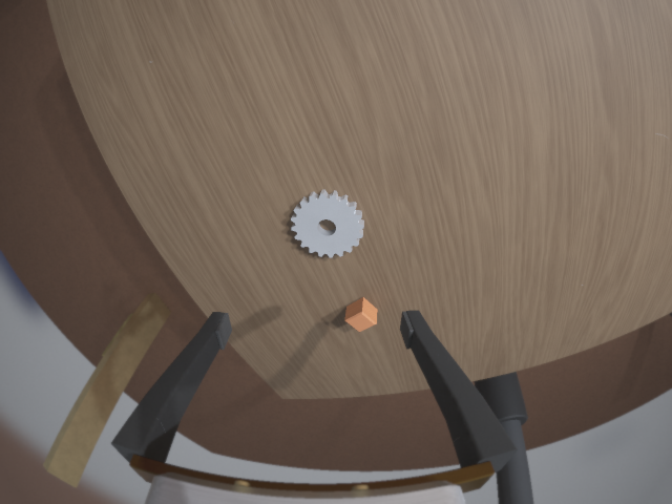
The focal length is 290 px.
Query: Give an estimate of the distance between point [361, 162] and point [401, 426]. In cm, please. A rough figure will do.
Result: 275 cm
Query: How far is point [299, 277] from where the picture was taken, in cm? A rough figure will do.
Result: 27 cm
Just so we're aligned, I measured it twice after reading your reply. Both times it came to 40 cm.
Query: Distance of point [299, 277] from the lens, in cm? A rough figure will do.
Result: 40 cm
